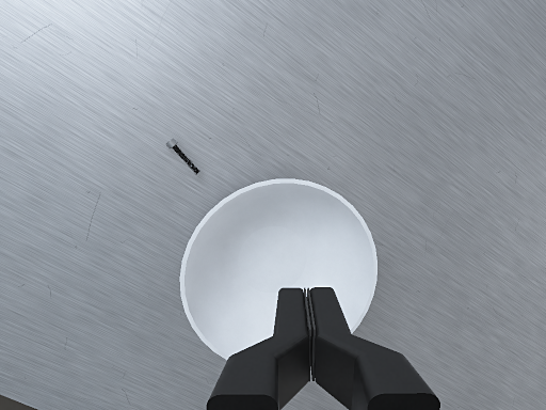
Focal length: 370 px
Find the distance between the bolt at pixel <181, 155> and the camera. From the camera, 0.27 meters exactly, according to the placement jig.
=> 0.27 meters
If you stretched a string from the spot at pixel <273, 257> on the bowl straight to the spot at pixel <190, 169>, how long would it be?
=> 0.097 meters
